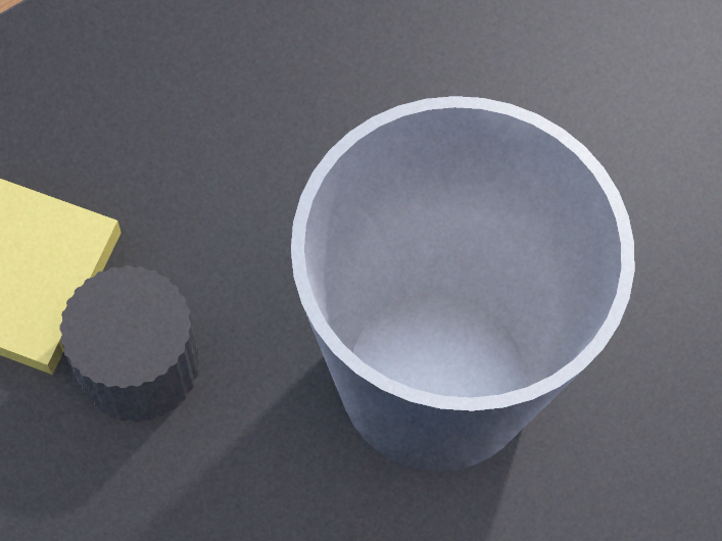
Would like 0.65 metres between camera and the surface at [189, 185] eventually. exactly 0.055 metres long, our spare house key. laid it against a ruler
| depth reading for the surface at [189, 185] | 0.45 metres |
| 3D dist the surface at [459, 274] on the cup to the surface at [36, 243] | 0.12 metres |
